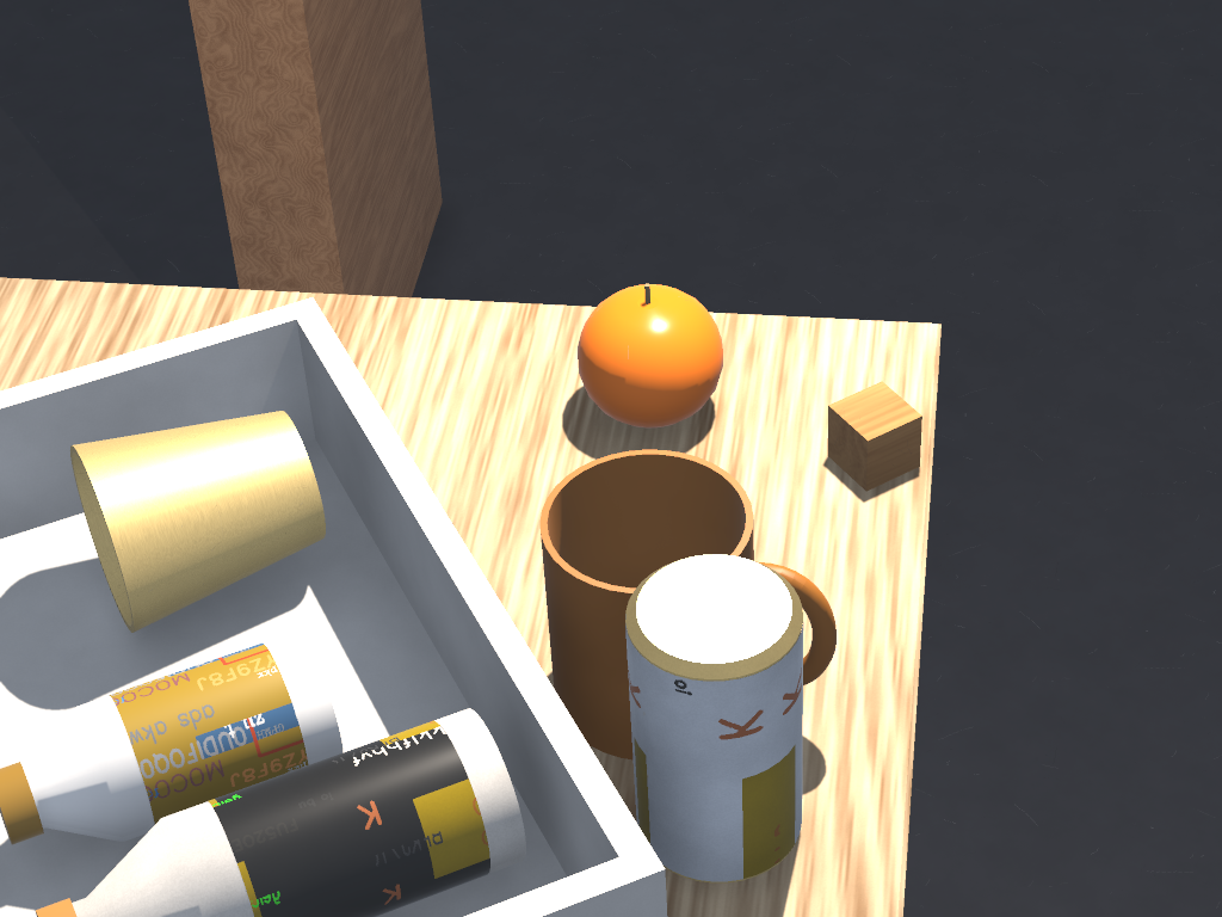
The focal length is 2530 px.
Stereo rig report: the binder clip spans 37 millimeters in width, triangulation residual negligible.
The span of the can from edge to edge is 64 millimeters.
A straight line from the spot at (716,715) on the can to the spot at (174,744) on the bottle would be 220 millimeters long.
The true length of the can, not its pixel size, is 133 millimeters.
